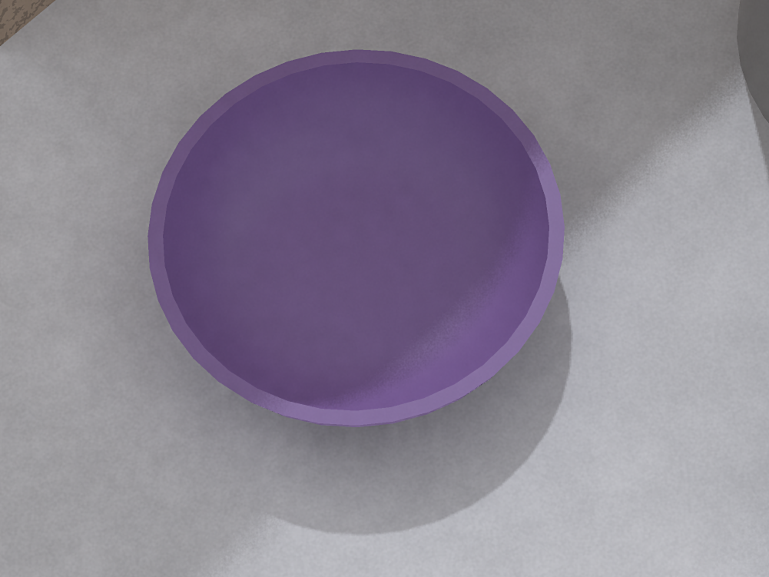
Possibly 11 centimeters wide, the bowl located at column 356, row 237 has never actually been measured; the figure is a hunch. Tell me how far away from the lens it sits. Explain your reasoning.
Physical size ≈ 8.1 cm
Opposite edges: (149, 226), (562, 250)
Size in the image = √((562 − 149)² + (250 − 226)²) = 414 px
Focal length ≈ 2620 px
Depth = focal length × physical size / size in the image = 2620 × 8.1 / 414 = 51.3 cm
